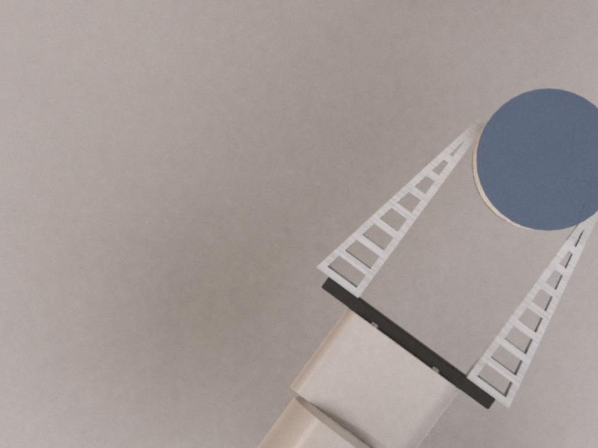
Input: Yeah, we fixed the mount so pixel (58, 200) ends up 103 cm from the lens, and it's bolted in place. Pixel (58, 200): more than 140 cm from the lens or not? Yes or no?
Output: No.
